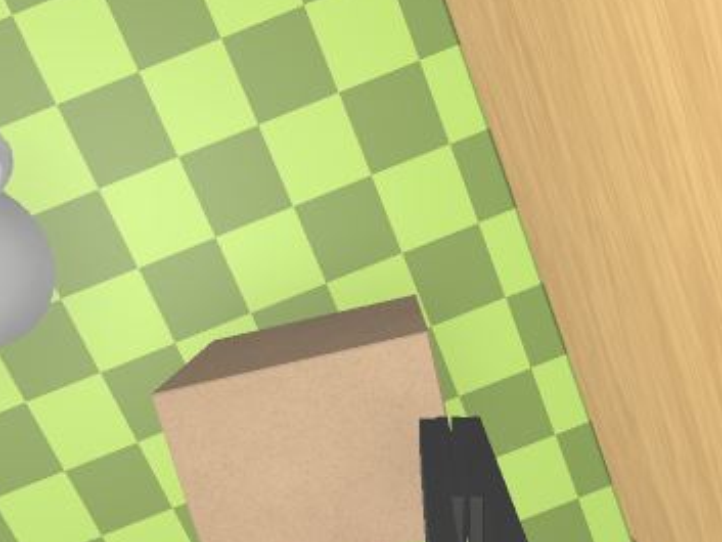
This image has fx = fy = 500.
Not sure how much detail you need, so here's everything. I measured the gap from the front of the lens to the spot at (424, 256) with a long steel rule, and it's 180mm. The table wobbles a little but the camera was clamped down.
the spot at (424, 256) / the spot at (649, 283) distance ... 126mm.
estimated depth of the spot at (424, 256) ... 180mm.
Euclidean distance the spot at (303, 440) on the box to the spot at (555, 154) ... 230mm.
